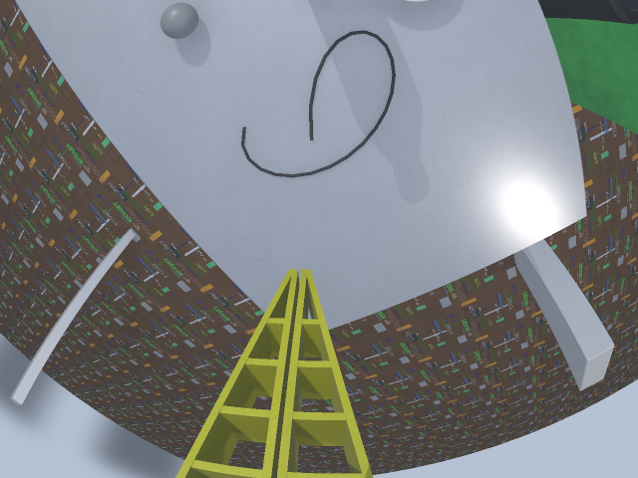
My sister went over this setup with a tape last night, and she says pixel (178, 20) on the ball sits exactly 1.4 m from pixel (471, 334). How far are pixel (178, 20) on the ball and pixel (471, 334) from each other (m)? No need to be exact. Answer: 1.4
